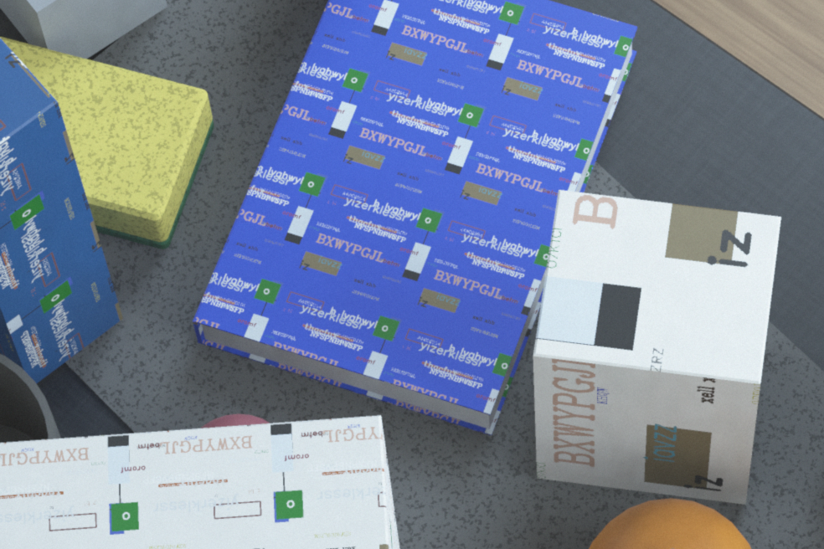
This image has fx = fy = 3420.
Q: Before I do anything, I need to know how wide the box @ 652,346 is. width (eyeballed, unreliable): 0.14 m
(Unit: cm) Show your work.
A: Depth ≈ 124.3 cm
Endpoints: (537, 332), (763, 360)
Span in pixels = sqrt((763 - 537)^2 + (360 - 332)^2) = 228 px
True span = depth * span in pixels / focal length = 124.3 * 228 / 3420 = 8.3 cm
